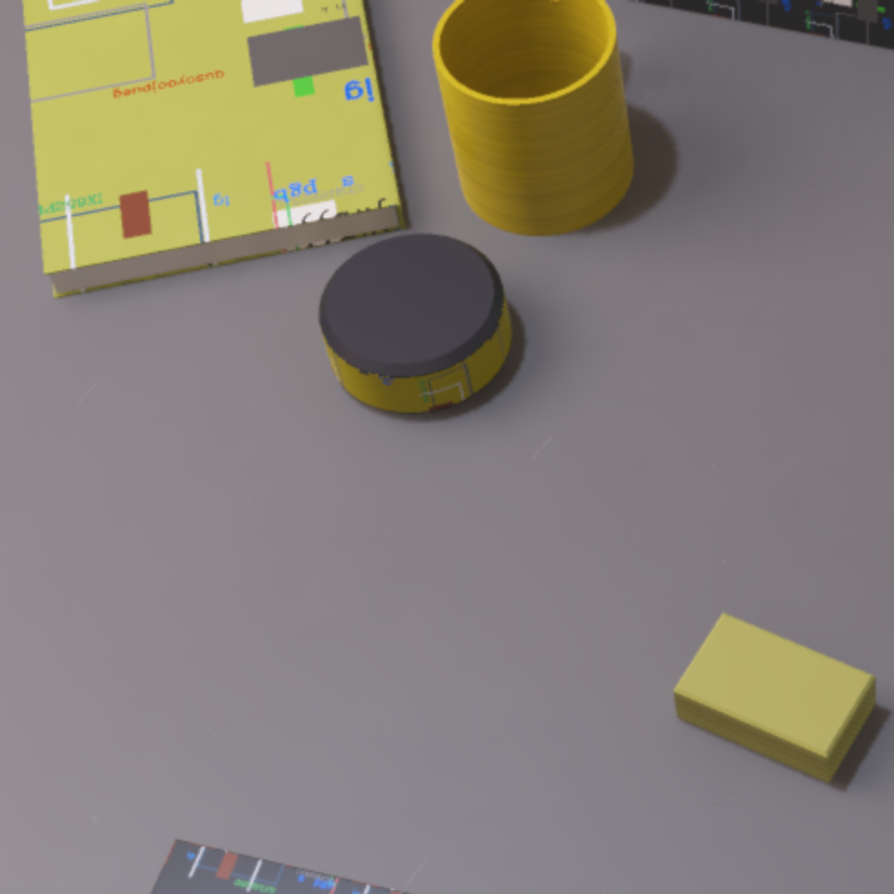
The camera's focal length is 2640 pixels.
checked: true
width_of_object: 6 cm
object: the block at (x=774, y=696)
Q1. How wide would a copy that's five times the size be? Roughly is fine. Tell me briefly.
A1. It works out to 30 cm.

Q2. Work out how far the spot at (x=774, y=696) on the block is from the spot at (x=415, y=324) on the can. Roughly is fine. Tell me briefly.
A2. Straight line: 32 cm.

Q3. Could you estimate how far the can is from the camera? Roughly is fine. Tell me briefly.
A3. That's 150 cm.

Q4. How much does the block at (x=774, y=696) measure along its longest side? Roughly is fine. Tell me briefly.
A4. 9 cm.

